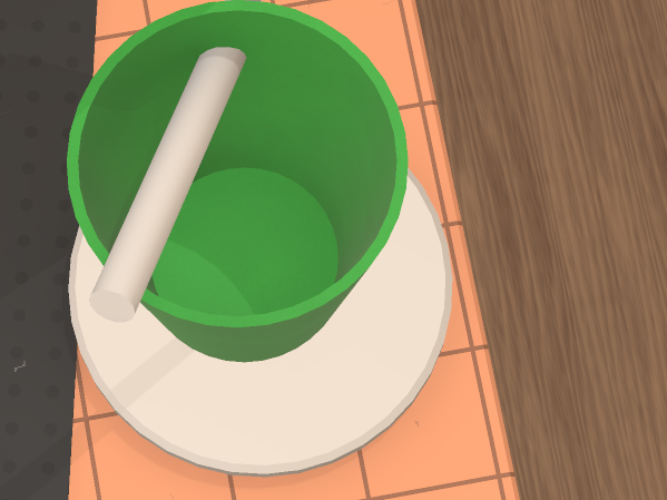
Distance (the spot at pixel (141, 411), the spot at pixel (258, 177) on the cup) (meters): 0.27
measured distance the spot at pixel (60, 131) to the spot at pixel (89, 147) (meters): 0.39
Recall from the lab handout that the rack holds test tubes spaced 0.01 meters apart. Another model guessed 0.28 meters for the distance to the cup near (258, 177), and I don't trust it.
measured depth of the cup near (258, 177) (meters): 0.76
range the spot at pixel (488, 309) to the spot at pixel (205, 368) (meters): 0.97
